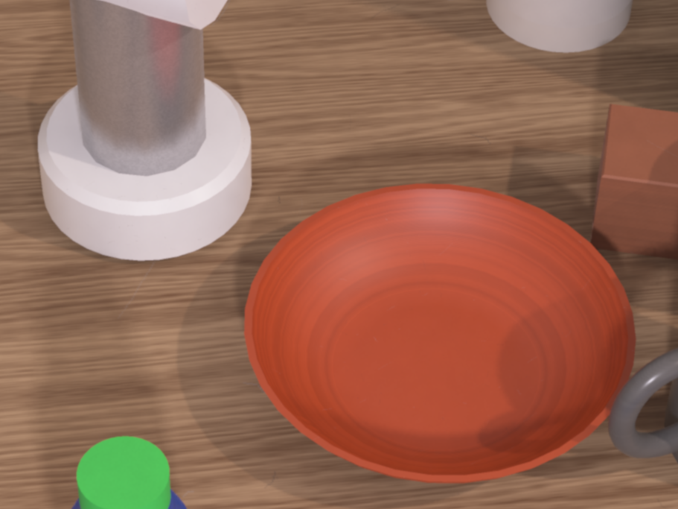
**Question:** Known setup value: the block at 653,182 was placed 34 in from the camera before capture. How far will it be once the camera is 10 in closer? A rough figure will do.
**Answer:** 24 in

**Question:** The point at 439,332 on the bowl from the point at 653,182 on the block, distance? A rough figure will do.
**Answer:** 4 in

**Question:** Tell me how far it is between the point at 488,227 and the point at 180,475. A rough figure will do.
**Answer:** 7 in

